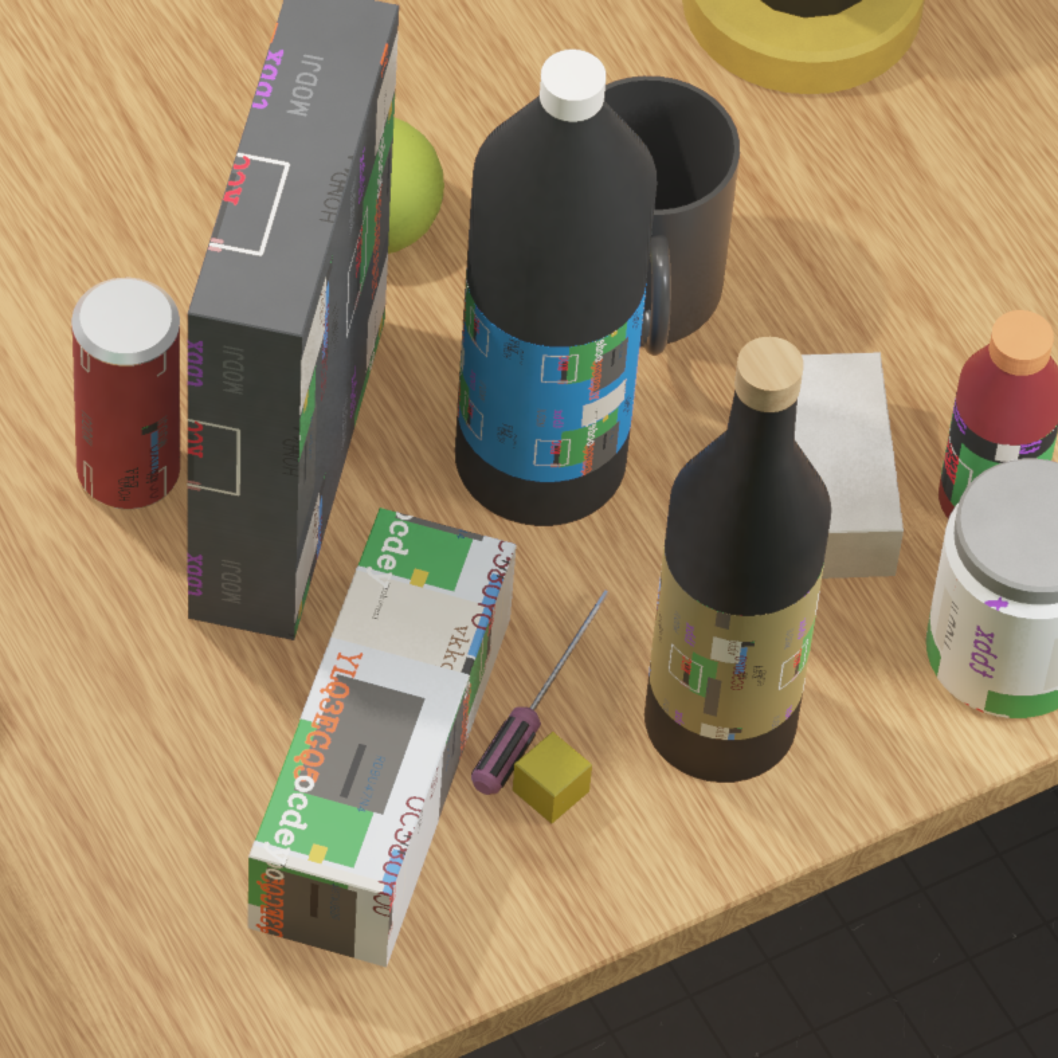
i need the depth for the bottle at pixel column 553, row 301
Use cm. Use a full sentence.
Along the camera's viewing axis, the bottle at pixel column 553, row 301 is 278 centimeters out.
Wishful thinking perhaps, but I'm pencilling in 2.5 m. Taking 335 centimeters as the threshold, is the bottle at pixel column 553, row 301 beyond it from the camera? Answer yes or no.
No.
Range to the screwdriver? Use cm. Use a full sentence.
Relative to the camera, the screwdriver sits at a depth of 285 centimeters.
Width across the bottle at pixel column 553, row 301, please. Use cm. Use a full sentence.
In reality, the bottle at pixel column 553, row 301 is 9 centimeters wide.
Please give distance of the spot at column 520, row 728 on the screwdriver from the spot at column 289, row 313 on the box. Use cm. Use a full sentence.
Going straight from the spot at column 520, row 728 on the screwdriver to the spot at column 289, row 313 on the box covers 28 centimeters.
